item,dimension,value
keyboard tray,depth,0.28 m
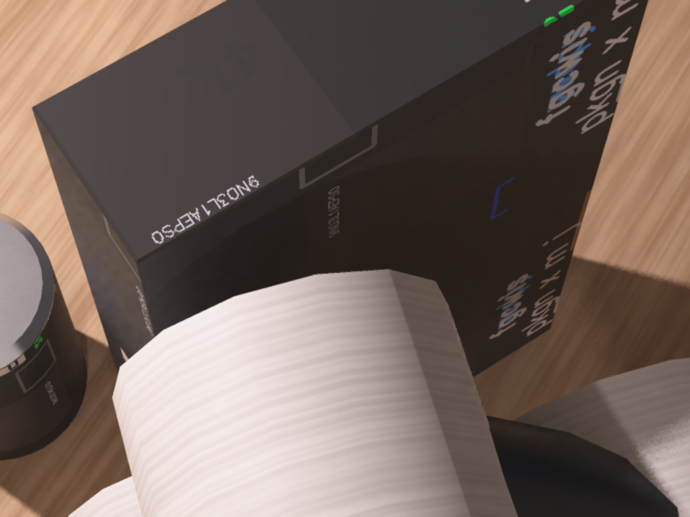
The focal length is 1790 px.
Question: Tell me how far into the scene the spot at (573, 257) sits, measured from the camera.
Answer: 0.82 m

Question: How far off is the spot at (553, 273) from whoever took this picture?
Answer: 0.74 m

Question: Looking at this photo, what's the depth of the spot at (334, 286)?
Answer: 0.5 m

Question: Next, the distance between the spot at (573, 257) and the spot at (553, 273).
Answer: 0.09 m

